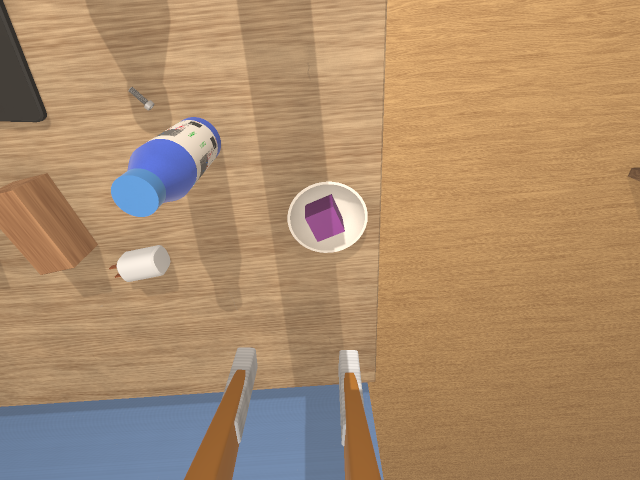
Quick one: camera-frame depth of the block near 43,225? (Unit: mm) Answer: 329 millimetres
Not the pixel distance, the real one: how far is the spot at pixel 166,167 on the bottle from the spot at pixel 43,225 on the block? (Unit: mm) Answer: 202 millimetres
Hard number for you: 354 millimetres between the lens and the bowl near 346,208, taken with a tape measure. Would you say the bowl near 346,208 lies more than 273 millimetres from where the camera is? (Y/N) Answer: Y
